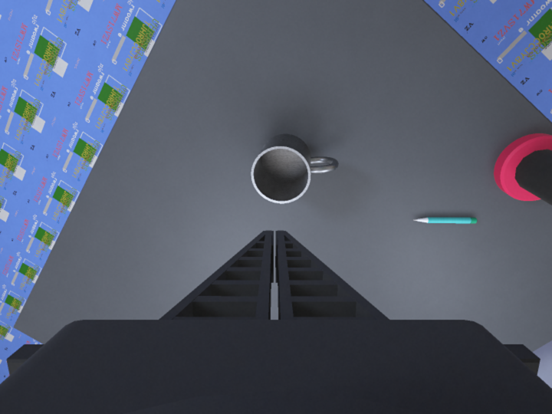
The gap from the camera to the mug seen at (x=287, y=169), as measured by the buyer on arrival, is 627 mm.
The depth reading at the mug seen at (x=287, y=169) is 627 mm.
